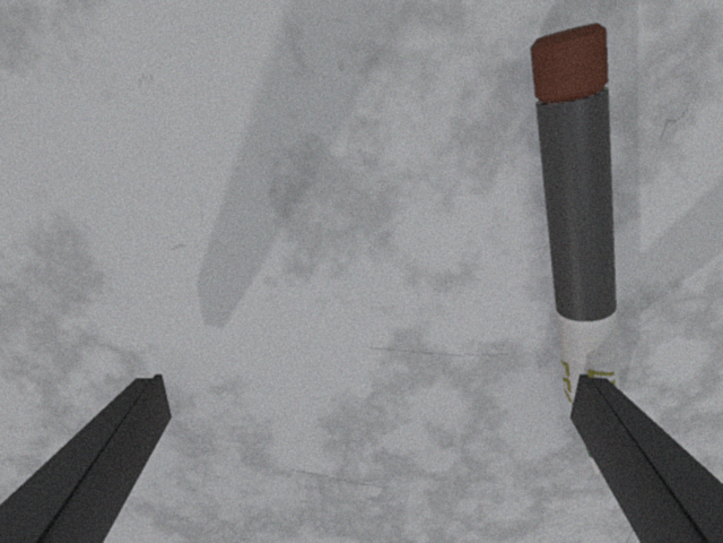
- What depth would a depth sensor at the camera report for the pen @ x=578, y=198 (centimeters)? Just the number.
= 7.1
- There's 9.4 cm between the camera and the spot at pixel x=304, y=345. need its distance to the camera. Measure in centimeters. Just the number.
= 9.4
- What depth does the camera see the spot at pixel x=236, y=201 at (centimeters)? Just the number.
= 8.1
